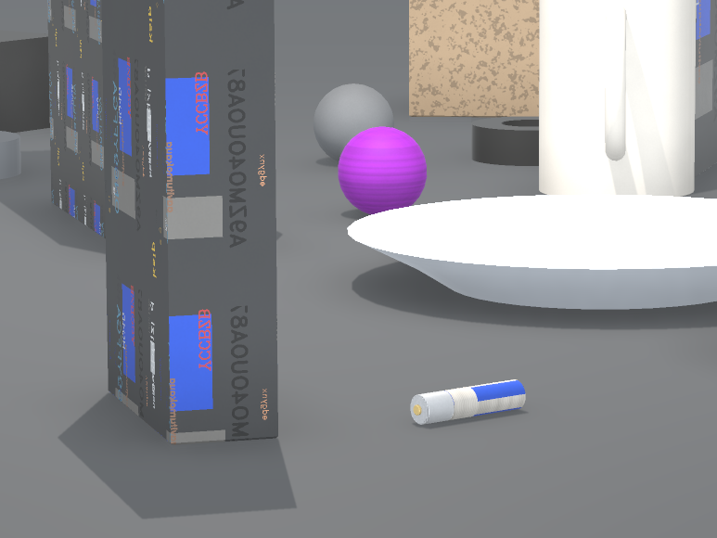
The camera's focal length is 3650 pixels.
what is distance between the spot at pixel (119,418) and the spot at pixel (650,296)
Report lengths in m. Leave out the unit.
0.29

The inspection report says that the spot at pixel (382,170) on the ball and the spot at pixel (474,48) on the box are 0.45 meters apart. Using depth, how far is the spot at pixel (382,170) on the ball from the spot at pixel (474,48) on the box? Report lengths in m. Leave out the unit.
0.45

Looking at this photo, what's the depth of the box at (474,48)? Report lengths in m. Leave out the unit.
2.26

